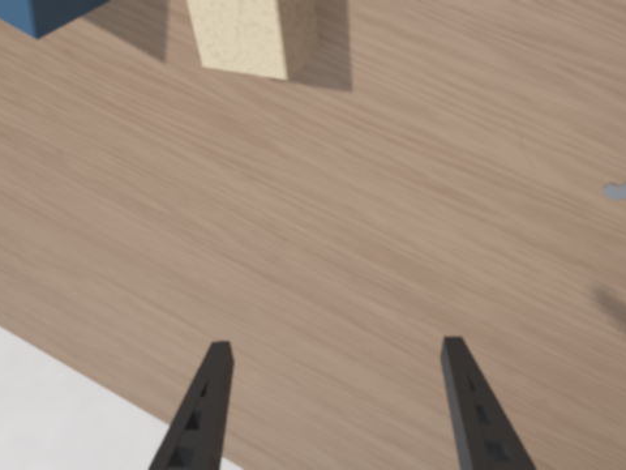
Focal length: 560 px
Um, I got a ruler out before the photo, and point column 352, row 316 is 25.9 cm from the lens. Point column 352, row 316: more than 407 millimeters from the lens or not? no
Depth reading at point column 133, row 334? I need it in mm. 391
